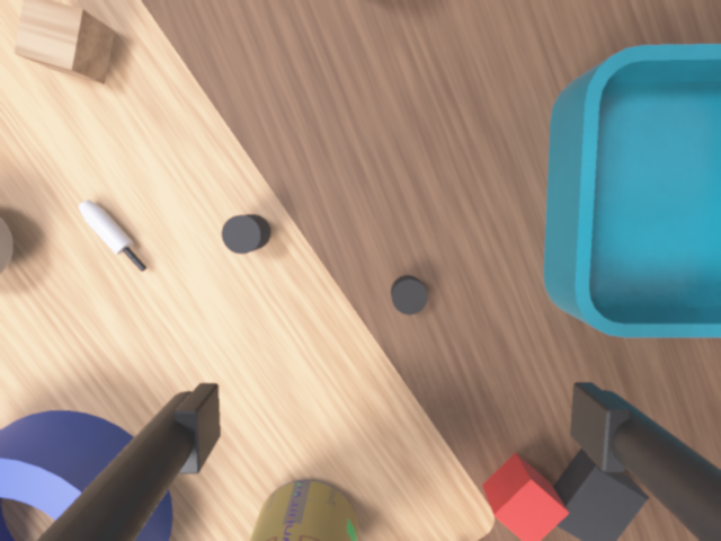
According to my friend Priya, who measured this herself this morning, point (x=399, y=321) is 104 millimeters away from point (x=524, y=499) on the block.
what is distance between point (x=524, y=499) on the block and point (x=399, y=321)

That's given as 104 millimeters.

